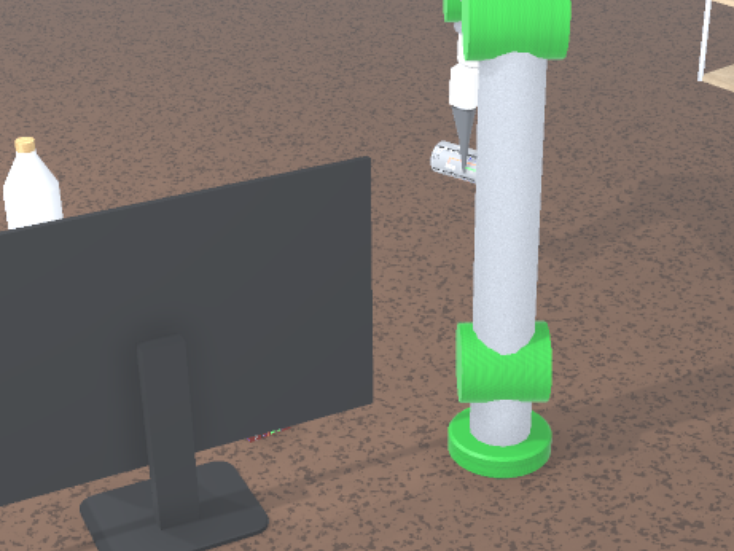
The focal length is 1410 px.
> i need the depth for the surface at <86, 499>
about 6.1 feet
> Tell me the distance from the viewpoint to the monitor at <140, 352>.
about 5.6 feet
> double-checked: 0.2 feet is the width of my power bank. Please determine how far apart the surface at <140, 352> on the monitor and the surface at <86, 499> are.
about 1 foot
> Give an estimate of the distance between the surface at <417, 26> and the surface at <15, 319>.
about 7.2 feet
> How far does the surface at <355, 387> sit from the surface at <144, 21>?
about 6.8 feet
